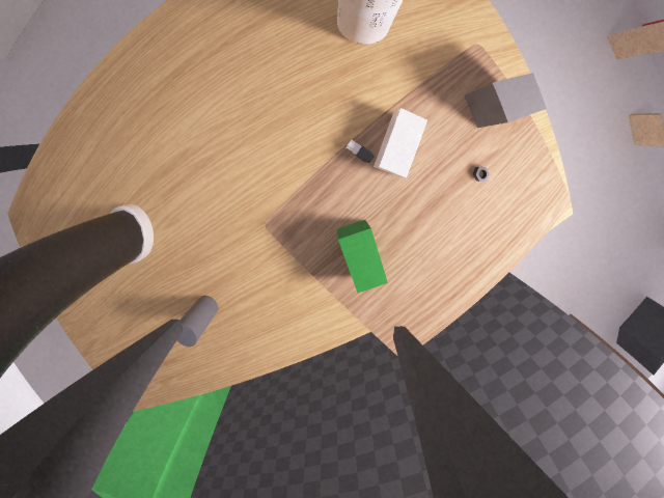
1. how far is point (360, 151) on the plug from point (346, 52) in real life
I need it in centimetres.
Roughly 13.5 centimetres.
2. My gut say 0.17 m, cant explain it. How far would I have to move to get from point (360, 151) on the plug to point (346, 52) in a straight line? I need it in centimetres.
Roughly 13.5 centimetres.
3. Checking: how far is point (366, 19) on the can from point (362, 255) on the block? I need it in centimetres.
Roughly 26.1 centimetres.
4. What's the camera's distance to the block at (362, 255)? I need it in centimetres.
Roughly 30.4 centimetres.
